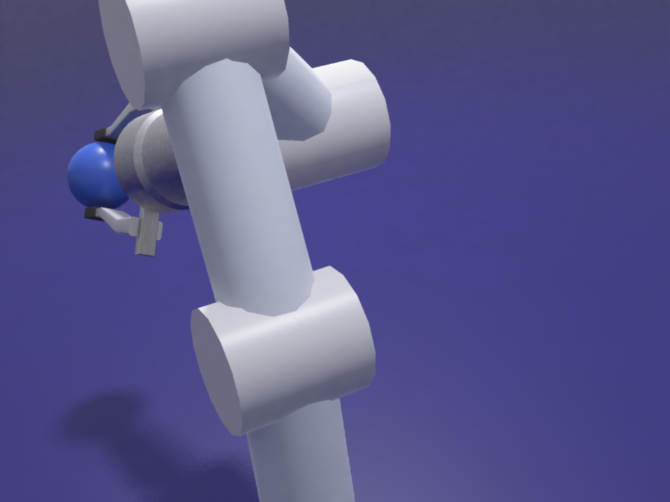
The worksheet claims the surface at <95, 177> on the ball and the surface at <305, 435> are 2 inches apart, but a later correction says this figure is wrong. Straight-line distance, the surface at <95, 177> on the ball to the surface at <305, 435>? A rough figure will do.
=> 13 inches
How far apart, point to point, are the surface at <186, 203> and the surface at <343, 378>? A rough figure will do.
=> 9 inches
